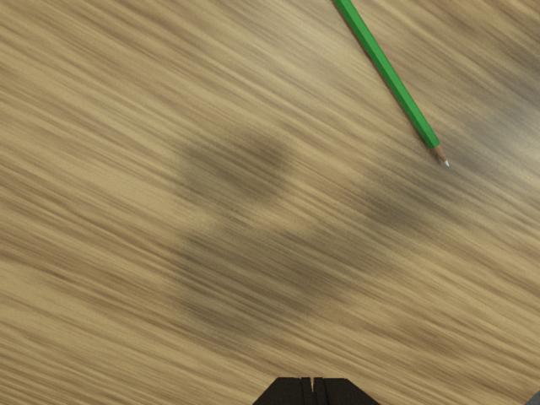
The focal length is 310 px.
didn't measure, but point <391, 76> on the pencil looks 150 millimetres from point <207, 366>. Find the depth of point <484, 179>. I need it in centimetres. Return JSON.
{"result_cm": 21.8}
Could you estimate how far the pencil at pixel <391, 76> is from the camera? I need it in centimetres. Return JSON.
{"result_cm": 19.2}
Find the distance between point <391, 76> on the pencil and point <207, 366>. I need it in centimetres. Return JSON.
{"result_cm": 26.2}
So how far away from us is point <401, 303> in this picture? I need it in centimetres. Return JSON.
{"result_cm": 24.8}
